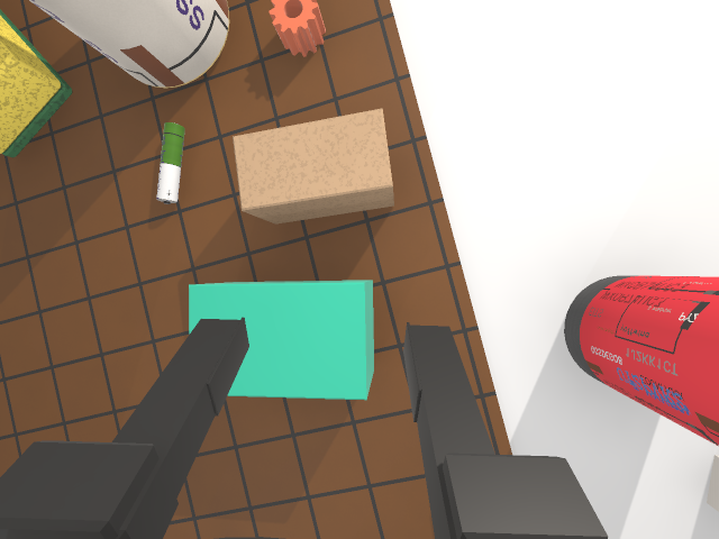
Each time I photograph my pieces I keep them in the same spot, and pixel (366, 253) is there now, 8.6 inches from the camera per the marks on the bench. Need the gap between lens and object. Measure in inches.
8.6 inches

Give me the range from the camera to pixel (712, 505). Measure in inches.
7.6 inches

